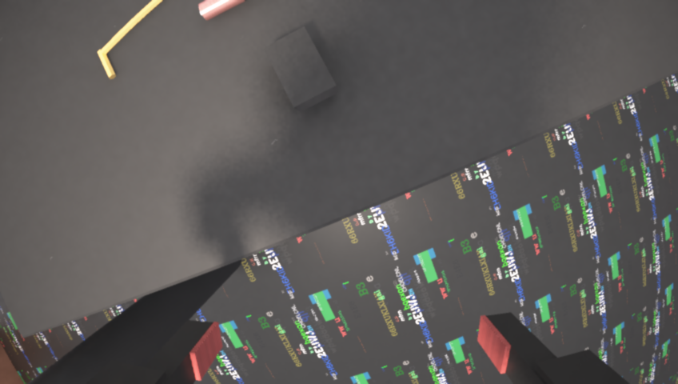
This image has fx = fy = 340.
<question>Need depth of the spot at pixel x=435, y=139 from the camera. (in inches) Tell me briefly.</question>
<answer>6.2 inches, roughly.</answer>
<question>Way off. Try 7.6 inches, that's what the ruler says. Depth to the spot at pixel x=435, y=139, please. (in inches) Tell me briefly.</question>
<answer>7.6 inches.</answer>
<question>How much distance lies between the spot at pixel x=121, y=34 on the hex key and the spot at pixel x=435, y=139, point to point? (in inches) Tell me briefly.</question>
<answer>8.8 inches</answer>
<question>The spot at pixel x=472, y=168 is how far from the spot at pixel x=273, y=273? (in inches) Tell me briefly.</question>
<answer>It comes to 28.7 inches.</answer>
